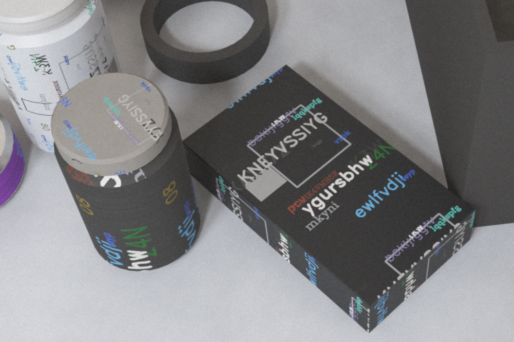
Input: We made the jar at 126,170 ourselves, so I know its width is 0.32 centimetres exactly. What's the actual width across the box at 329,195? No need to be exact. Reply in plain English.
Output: Just about 10 centimetres.
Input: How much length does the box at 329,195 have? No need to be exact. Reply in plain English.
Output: It comes to about 18 centimetres.
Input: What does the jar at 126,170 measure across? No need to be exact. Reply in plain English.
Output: About 7 centimetres, going by the photo. Is 0.32 centimetres a typo?
